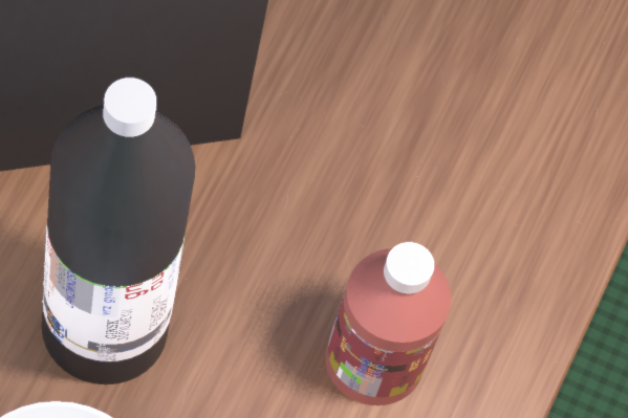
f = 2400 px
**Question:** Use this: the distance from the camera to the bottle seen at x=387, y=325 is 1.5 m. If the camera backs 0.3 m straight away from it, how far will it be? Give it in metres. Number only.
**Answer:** 1.8

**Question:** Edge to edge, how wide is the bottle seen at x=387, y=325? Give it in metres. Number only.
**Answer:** 0.06

